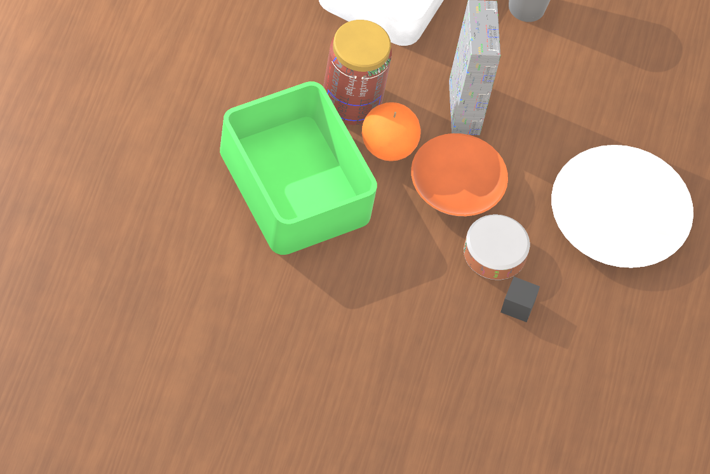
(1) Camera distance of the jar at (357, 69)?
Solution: 3.7 m
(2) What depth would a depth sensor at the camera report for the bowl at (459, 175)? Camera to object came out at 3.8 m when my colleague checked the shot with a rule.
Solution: 3.8 m
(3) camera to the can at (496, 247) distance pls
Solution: 3.7 m
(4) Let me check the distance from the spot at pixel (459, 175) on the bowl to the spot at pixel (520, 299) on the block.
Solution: 0.2 m
